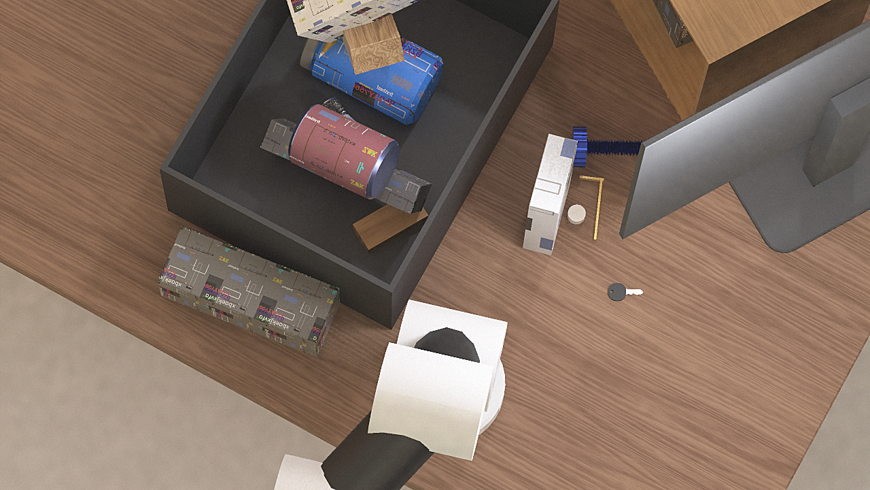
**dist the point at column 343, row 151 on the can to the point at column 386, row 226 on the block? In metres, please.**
0.15 m

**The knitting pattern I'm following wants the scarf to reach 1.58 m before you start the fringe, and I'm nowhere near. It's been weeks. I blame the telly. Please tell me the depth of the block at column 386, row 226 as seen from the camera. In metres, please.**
4.13 m

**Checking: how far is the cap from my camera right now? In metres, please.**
4.15 m

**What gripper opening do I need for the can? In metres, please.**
0.07 m

